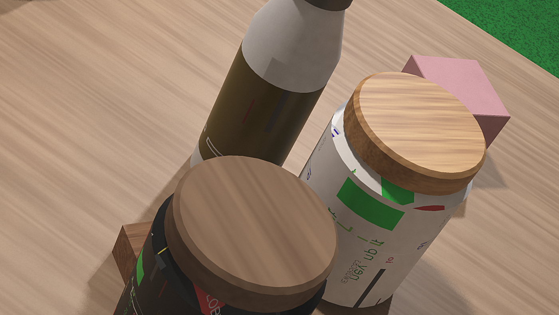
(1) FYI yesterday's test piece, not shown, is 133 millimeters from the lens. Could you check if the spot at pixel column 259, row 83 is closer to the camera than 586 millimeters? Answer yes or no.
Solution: yes
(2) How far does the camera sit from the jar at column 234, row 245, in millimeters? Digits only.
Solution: 335
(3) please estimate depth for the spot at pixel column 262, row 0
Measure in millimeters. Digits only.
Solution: 624
